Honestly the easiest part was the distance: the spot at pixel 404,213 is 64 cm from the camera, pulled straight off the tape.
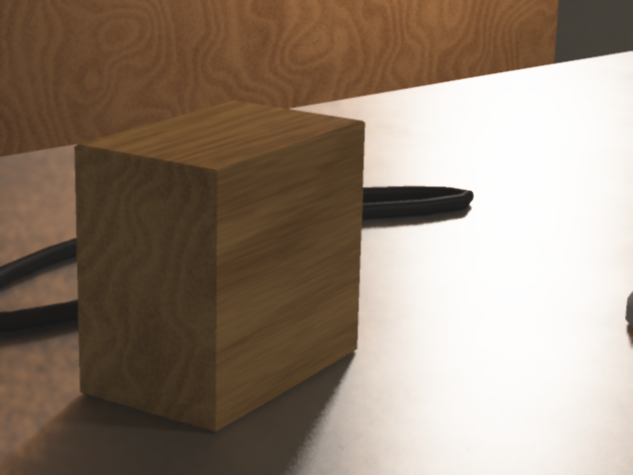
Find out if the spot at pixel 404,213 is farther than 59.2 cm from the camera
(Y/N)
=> Y
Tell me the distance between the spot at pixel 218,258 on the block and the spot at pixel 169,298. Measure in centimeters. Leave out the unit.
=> 2.2
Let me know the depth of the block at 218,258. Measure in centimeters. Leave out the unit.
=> 41.1
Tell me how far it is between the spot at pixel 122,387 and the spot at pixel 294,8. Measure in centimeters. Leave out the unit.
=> 89.6
